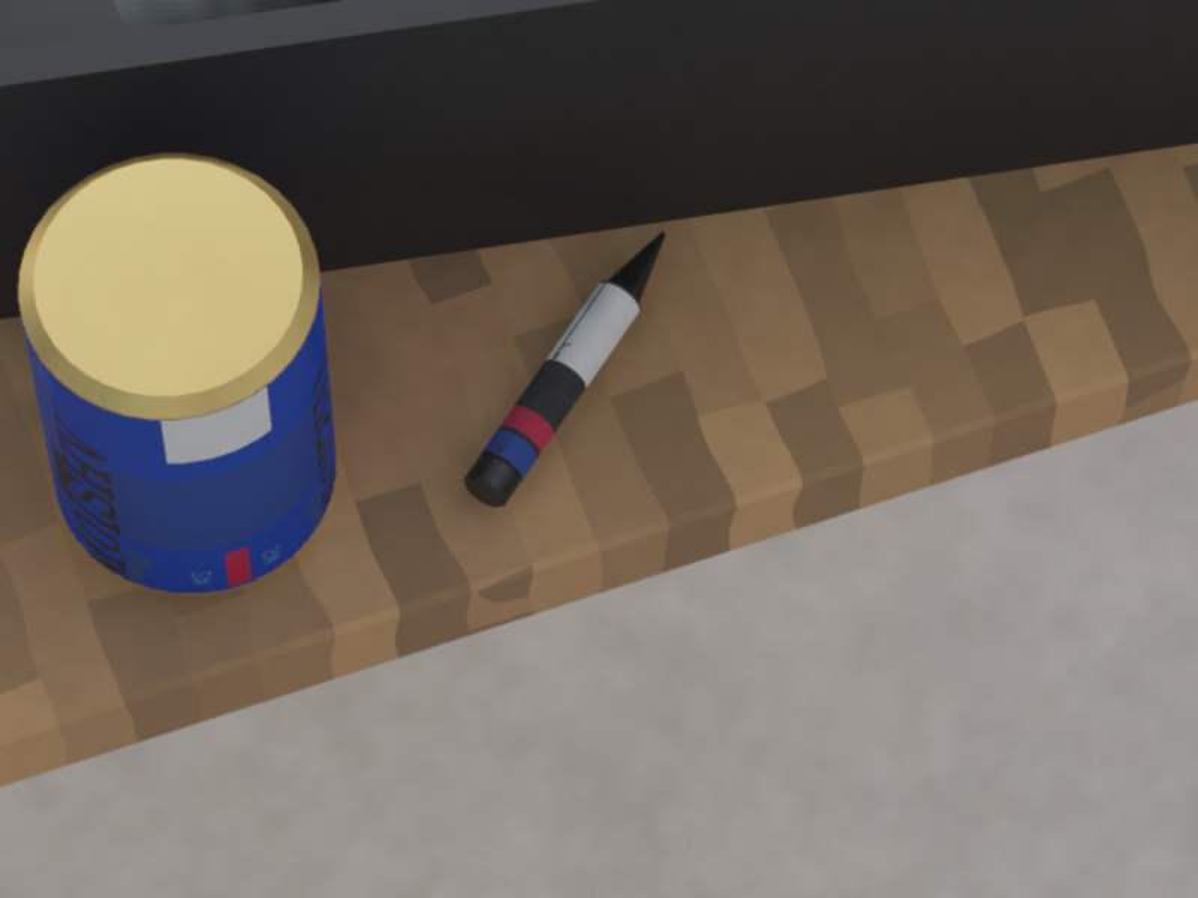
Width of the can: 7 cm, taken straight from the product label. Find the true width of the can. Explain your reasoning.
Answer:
Real size = 7.0 cm (from the question)
There's nothing to calculate: the width is 7.0 cm.
